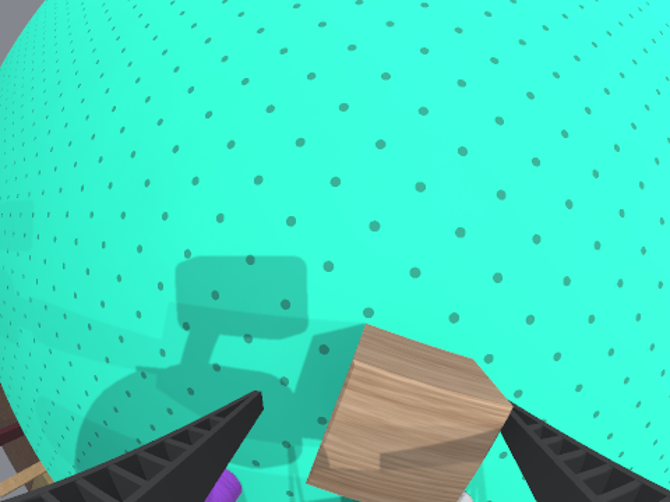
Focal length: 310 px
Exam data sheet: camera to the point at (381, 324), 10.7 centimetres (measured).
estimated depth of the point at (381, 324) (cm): 10.7
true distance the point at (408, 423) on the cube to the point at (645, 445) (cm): 16.4
